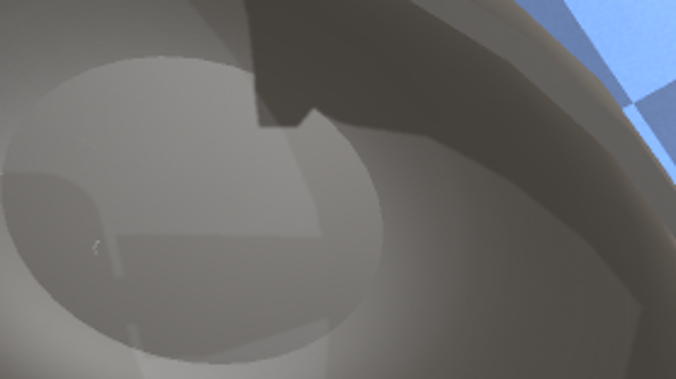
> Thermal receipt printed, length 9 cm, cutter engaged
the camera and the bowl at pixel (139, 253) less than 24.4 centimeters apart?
yep
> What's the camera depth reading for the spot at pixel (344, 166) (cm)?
~17.5 centimeters
